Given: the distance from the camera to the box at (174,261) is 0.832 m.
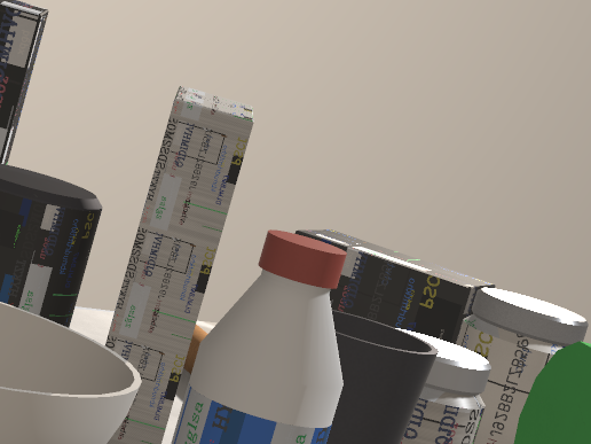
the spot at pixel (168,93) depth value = 4.112 m.
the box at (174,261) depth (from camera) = 0.832 m.
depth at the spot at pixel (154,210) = 0.83 m.
